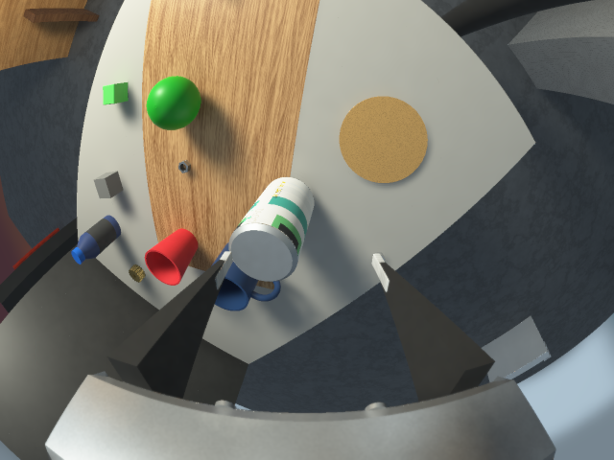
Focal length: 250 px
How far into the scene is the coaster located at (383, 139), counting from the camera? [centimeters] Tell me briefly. Approximately 25.7 centimetres.
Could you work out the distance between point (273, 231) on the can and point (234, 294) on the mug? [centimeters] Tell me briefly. About 20.5 centimetres apart.
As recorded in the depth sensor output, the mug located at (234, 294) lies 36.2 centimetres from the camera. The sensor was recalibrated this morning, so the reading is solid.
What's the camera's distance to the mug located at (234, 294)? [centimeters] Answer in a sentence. The camera is 36.2 centimetres from the mug located at (234, 294).
